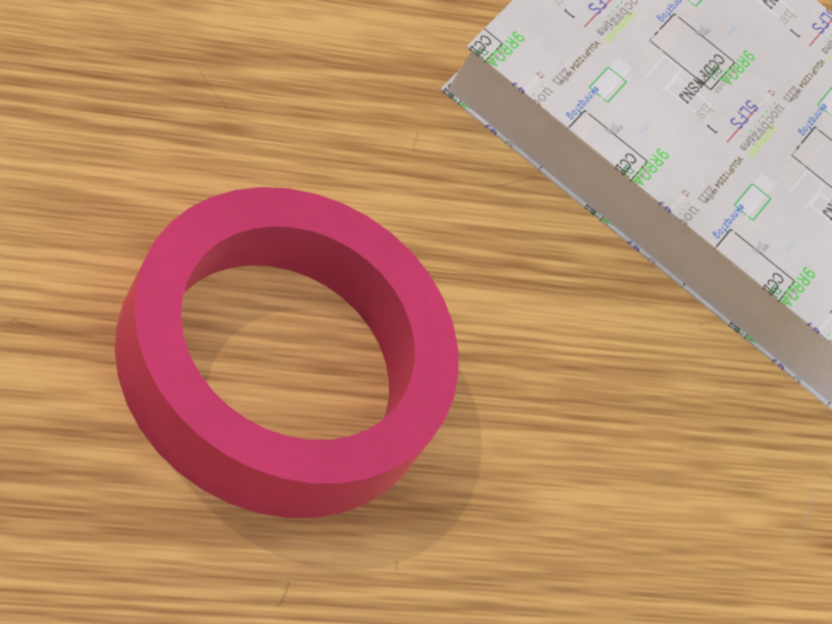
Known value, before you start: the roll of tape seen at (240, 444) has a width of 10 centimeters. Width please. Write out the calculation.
Physical size = 10.0 cm (as stated)
No estimate is needed, so the answer is 10.0 cm.
